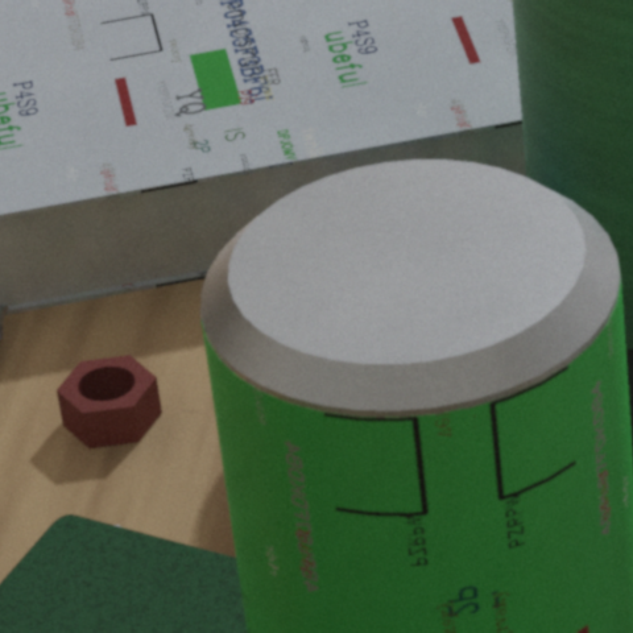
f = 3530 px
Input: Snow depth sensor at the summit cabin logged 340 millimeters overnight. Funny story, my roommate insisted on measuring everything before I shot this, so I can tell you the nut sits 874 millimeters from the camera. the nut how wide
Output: 25 millimeters
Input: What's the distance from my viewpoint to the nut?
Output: 874 millimeters
